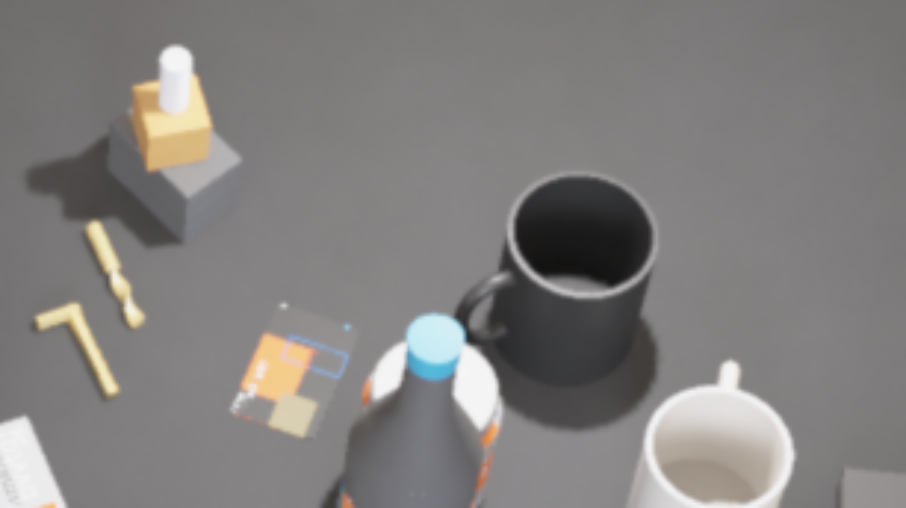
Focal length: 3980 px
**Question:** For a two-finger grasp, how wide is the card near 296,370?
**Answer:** 0.05 m

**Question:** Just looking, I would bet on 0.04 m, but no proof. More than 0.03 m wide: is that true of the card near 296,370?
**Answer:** yes

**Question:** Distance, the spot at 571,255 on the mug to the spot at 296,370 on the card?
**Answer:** 0.19 m

